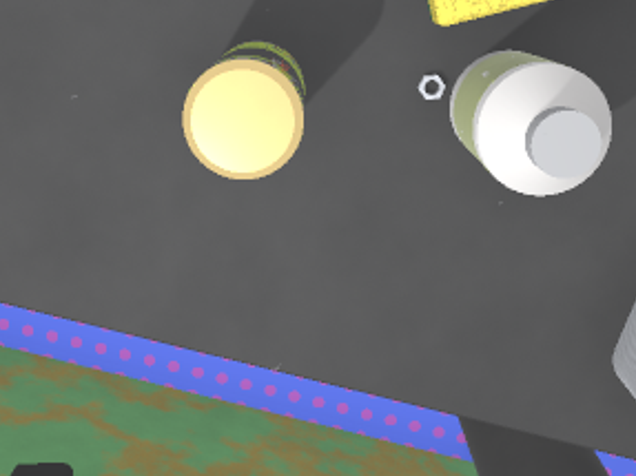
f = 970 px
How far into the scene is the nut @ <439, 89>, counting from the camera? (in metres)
0.541
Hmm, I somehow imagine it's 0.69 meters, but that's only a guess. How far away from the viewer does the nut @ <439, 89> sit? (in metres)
0.541
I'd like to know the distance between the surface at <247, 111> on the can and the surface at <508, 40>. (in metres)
0.193
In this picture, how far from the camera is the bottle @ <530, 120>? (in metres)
0.438
